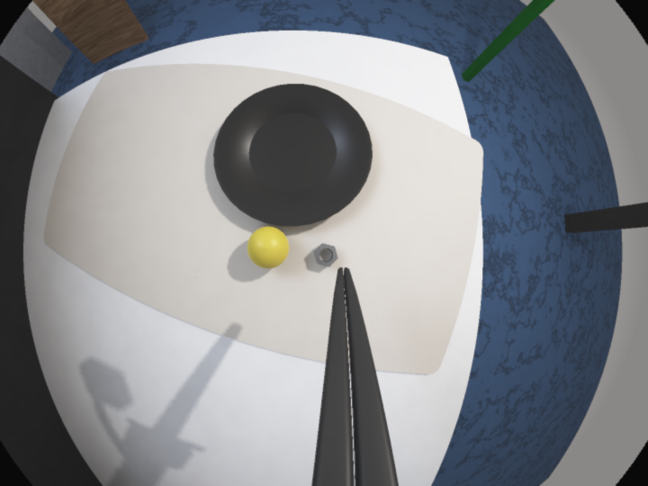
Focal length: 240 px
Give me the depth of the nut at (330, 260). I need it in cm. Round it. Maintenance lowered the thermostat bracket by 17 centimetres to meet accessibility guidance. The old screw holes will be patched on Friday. 21 centimetres.
